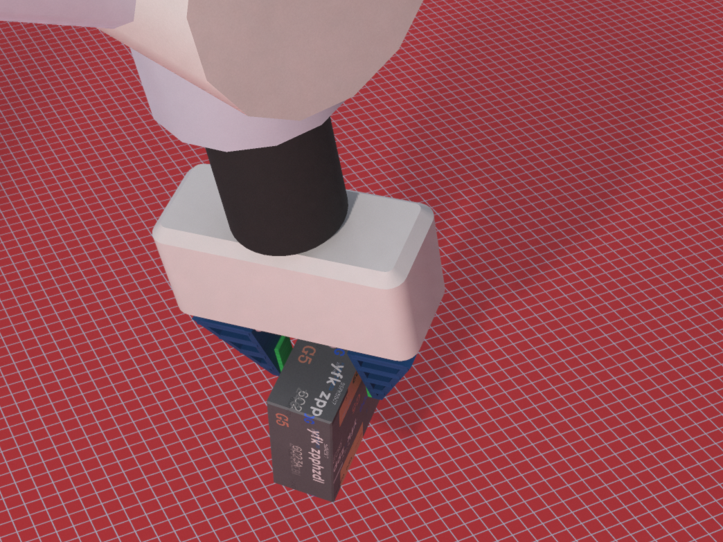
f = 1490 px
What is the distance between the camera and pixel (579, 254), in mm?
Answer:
approx. 953 mm
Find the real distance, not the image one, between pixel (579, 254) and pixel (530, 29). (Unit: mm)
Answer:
approx. 319 mm
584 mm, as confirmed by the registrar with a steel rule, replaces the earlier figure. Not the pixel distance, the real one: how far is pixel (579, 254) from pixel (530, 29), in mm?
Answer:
584 mm
